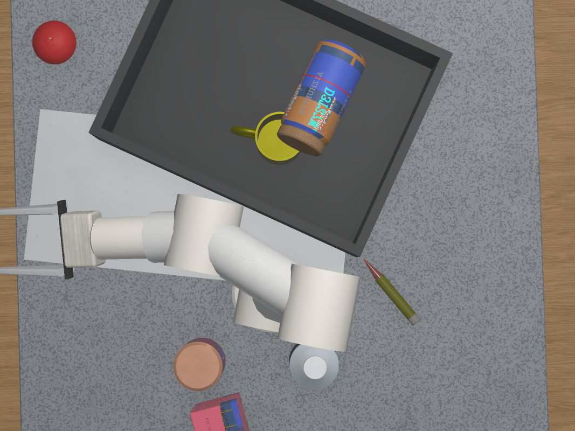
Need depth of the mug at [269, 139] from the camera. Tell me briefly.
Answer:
The mug at [269, 139] is at a depth of 2.16 meters.
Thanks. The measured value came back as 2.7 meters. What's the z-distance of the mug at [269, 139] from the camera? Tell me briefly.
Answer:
The distance between the lens and the mug at [269, 139] is 2.7 meters.
